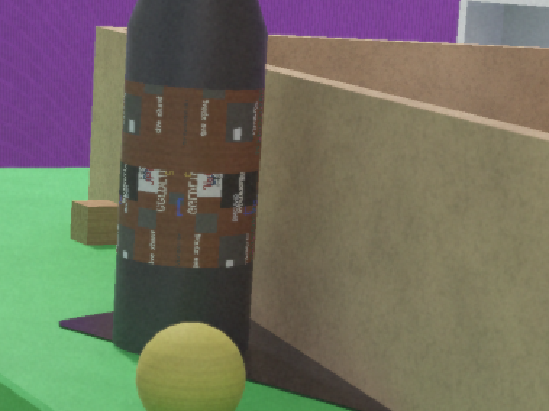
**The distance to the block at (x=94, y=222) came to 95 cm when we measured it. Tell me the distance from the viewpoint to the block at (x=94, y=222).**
95 cm.

